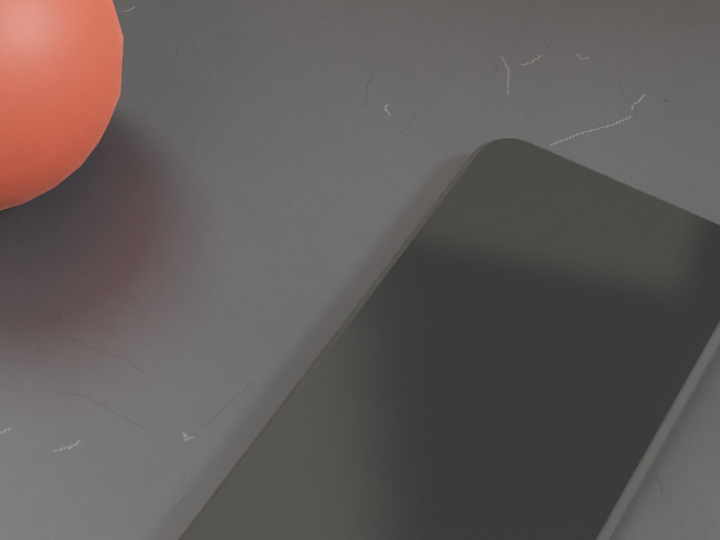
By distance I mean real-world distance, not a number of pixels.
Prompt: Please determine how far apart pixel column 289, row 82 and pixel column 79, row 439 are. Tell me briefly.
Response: Roughly 11.4 centimetres.

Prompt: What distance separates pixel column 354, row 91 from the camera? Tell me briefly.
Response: About 33.1 centimetres from the camera.

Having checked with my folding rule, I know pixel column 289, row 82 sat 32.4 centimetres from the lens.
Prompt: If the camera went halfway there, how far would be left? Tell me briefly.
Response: It works out to 16.2 centimetres.

